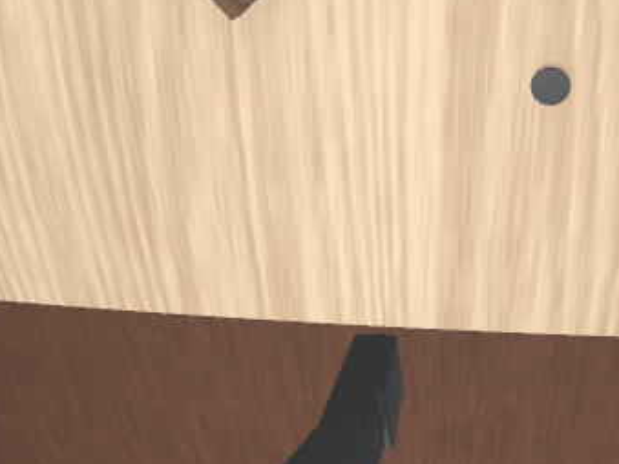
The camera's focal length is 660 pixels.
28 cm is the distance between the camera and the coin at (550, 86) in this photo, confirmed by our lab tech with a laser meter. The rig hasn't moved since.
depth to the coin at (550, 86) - 28 cm
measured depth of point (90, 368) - 131.2 cm
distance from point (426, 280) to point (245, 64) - 14.7 cm
